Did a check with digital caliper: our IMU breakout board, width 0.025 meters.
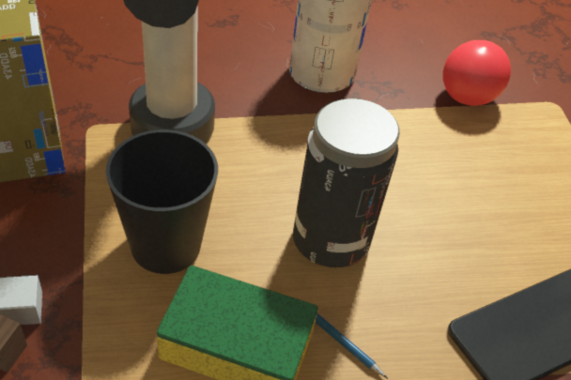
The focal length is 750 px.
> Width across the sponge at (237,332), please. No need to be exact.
0.11 meters
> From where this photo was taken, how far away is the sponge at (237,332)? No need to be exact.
0.58 meters
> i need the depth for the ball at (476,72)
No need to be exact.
0.76 meters
